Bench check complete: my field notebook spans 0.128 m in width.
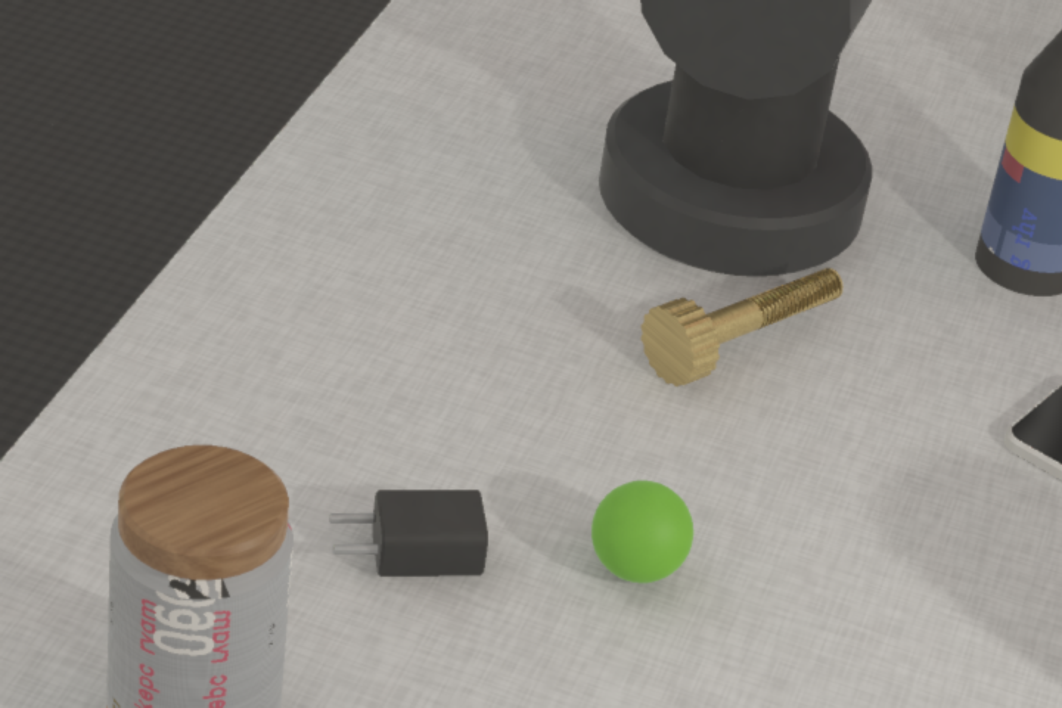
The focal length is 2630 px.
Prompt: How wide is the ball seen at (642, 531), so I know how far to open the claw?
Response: 0.041 m.

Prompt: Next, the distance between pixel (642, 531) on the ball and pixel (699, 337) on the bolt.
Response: 0.143 m.

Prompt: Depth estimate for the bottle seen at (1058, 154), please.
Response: 1.262 m.

